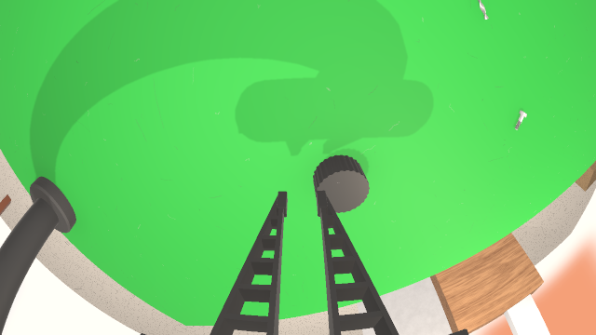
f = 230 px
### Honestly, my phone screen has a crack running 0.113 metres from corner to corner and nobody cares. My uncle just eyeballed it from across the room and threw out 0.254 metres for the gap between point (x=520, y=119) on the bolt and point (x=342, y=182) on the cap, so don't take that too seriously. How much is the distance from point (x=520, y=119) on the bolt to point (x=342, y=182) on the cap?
~0.208 metres

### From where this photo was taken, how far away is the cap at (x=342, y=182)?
~0.166 metres

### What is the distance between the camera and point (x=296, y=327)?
~2.13 metres

